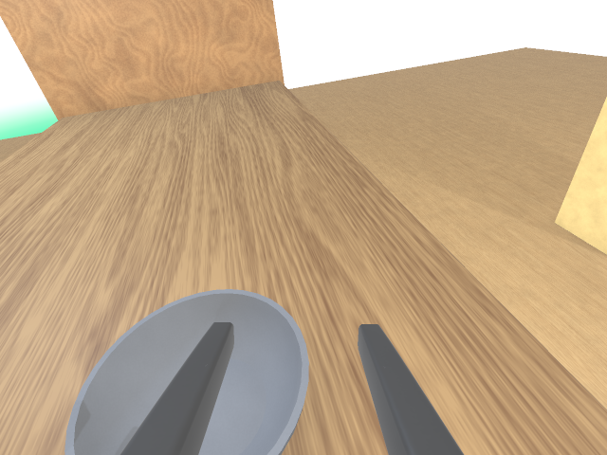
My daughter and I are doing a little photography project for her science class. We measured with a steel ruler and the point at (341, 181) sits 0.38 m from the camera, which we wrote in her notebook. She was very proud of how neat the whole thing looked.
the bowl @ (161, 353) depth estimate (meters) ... 0.19
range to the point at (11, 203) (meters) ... 0.44
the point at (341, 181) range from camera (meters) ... 0.38
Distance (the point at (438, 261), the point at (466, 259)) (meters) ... 1.46
